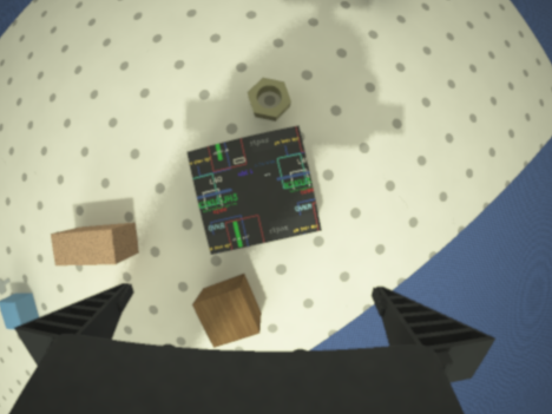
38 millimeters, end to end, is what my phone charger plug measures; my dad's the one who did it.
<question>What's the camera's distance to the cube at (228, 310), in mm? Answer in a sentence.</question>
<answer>It's about 268 millimeters away.</answer>
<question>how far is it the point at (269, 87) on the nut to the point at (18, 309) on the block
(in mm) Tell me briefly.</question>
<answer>~415 millimeters</answer>
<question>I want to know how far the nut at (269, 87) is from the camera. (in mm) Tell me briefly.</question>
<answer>Looks like 294 millimeters.</answer>
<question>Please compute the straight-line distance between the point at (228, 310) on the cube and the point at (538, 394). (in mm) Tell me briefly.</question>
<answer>Around 2420 millimeters.</answer>
